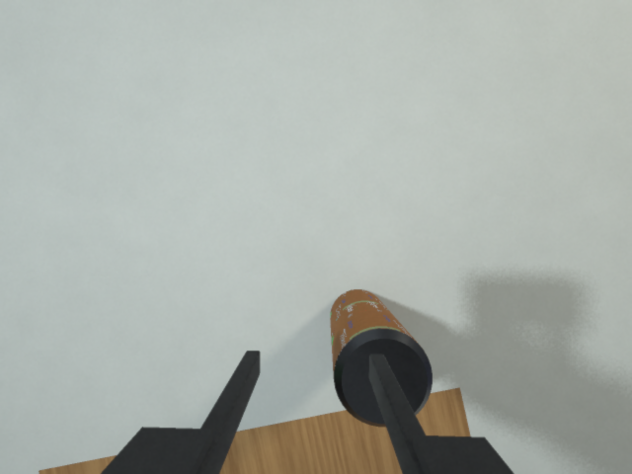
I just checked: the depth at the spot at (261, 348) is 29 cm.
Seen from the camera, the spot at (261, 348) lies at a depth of 29 cm.
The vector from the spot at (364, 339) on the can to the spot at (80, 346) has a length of 29.7 cm.
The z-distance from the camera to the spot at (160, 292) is 29.3 cm.
